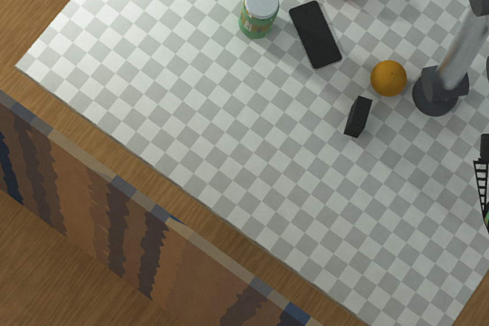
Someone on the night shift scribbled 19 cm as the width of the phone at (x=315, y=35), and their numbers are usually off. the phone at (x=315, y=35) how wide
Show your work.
Depth ≈ 305.5 cm
Edges: (300, 41), (329, 28)
Span in the image = √((329 - 300)² + (41 - 28)²) = 32 px
Focal length ≈ 1390 px
Actual span = depth × span in the image / focal length = 305.5 × 32 / 1390 = 7.0 cm
